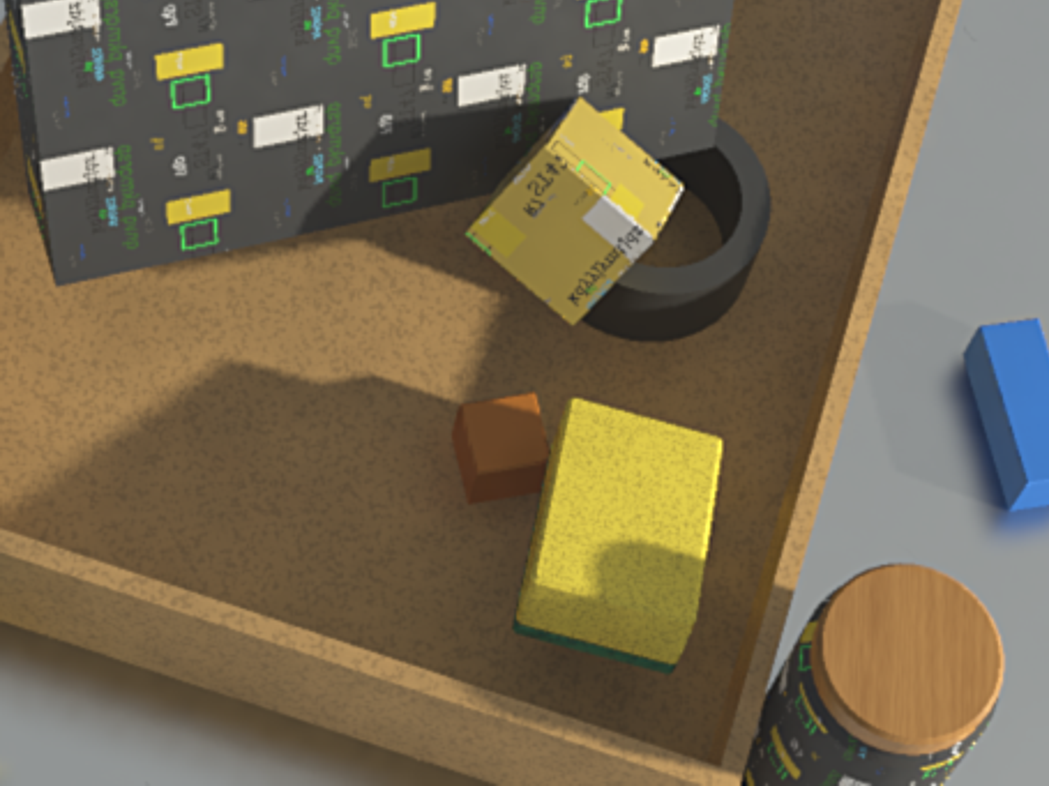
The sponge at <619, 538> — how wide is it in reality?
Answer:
7.1cm.
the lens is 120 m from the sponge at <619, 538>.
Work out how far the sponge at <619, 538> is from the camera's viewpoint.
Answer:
It looks closer to 119.7cm, so I'd double-check that 120 m.
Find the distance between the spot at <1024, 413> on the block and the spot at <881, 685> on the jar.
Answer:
22.8cm.
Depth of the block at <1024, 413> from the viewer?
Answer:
133cm.
